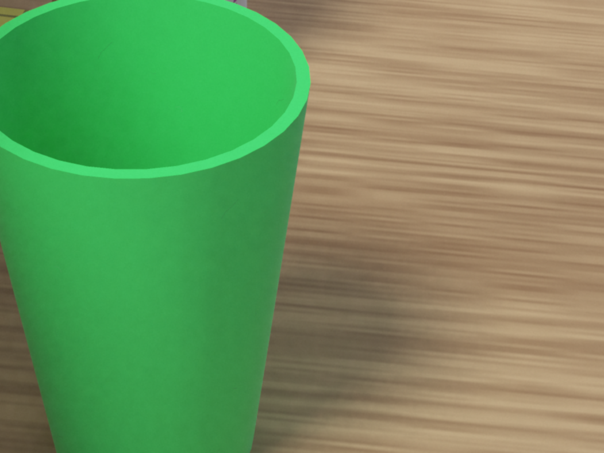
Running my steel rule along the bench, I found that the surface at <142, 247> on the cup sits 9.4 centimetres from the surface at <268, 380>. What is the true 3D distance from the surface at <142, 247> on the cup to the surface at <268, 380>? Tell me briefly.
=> It's 9.4 centimetres, as stated.
